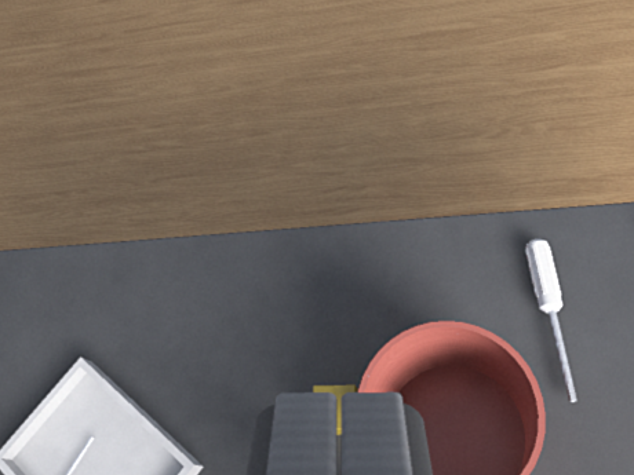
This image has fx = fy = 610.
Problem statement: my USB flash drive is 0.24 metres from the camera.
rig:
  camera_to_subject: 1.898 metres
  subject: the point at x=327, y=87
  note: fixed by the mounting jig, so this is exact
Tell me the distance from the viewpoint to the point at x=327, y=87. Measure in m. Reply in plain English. 1.898 metres, going by the figure you gave.
